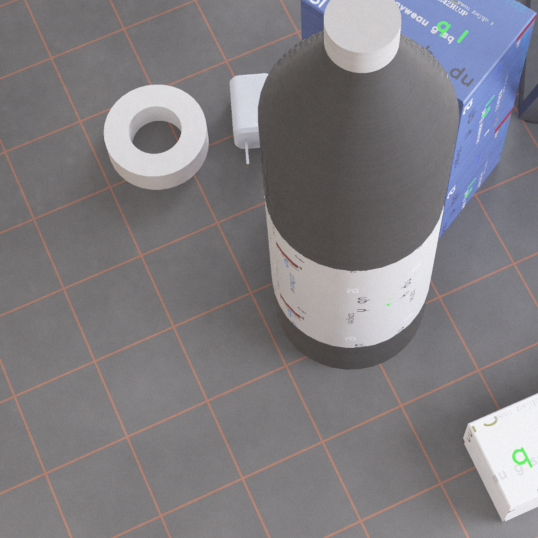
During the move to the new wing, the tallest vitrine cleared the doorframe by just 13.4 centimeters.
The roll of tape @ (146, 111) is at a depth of 88.7 centimeters.
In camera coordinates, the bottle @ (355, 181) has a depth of 61.5 centimeters.
